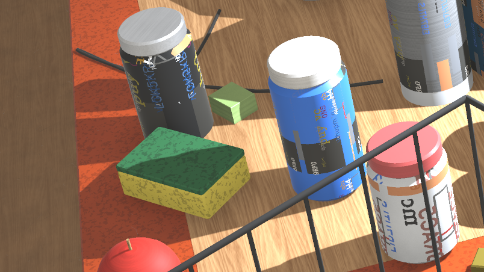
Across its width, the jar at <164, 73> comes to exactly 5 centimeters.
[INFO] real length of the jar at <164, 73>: 9 centimeters
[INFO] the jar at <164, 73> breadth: 5 centimeters
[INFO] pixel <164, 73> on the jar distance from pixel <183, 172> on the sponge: 7 centimeters
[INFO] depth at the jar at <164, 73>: 120 centimeters
